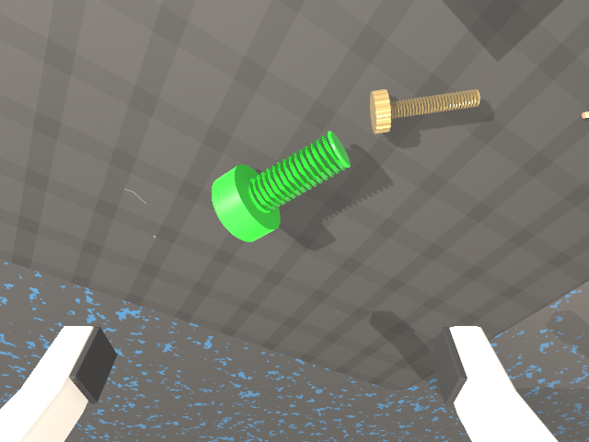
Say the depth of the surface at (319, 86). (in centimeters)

17.1

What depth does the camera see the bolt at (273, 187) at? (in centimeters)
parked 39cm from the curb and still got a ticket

17.6

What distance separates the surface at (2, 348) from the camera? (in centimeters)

31.9

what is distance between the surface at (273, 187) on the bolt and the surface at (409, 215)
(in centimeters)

9.1

